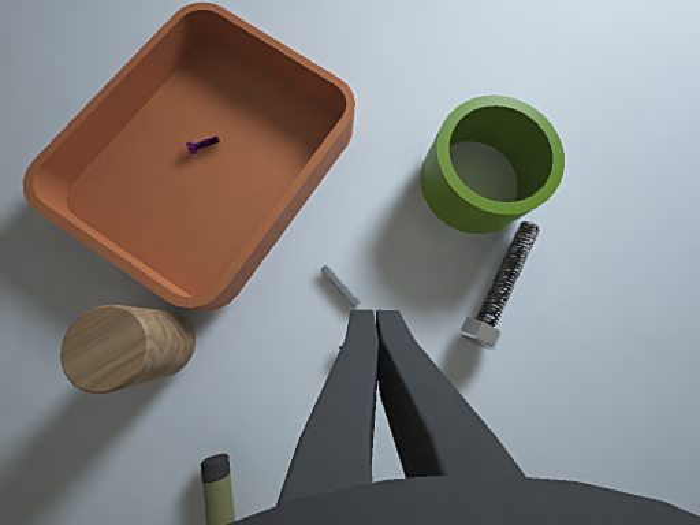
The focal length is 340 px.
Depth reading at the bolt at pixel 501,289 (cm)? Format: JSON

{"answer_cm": 25.1}

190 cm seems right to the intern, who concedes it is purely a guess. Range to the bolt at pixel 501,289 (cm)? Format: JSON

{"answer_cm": 25.1}

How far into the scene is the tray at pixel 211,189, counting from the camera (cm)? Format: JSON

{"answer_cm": 27.3}

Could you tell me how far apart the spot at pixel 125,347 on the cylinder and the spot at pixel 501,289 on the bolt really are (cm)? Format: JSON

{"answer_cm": 24.8}

